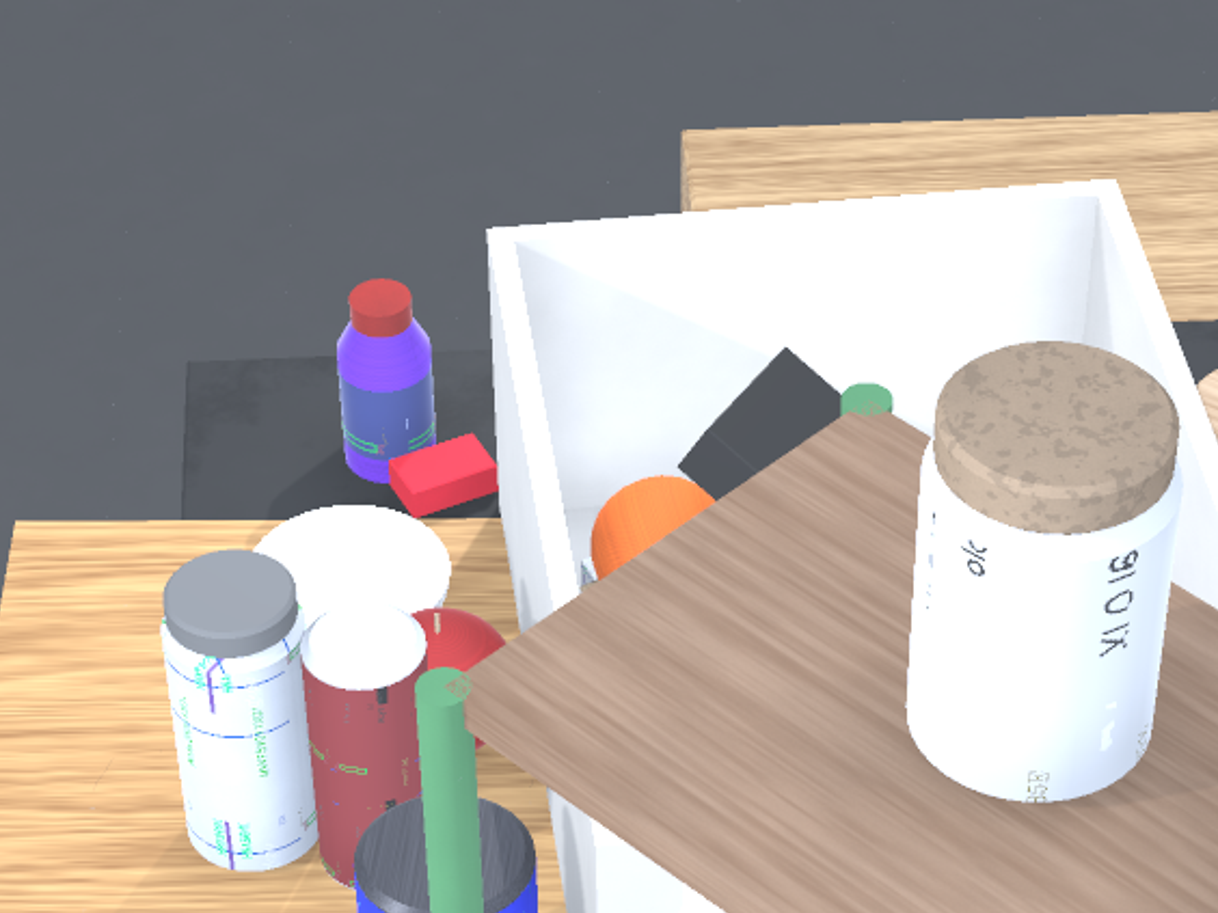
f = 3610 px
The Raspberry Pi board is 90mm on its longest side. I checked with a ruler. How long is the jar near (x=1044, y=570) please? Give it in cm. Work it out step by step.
Depth ≈ 89.3 cm
Opposite edges: (1011, 799), (1068, 343)
Apparent span = √((1068 − 1011)² + (799 − 343)²) = 460 px
Actual span = depth × apparent span ÷ focal length = 89.3 × 460 ÷ 3610 = 11.4 cm
